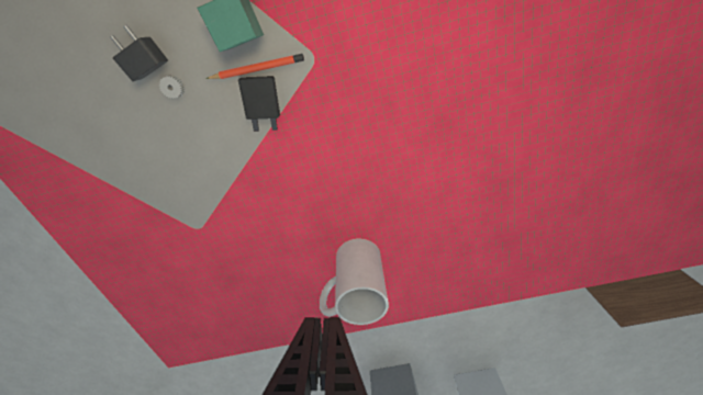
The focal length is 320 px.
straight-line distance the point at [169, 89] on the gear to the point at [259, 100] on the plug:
10 centimetres
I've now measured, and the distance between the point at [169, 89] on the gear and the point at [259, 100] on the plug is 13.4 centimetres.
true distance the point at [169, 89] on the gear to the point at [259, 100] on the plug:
13.4 centimetres
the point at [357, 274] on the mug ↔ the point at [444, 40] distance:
39.1 centimetres
